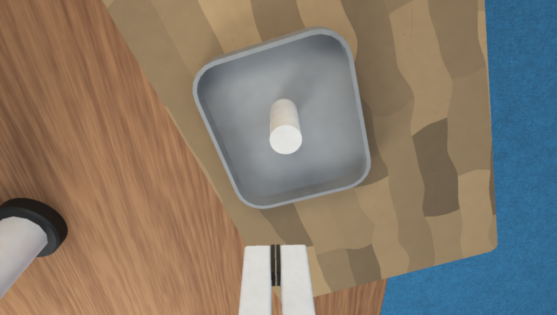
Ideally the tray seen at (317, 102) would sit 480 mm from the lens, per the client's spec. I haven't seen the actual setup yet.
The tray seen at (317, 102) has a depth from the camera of 350 mm.
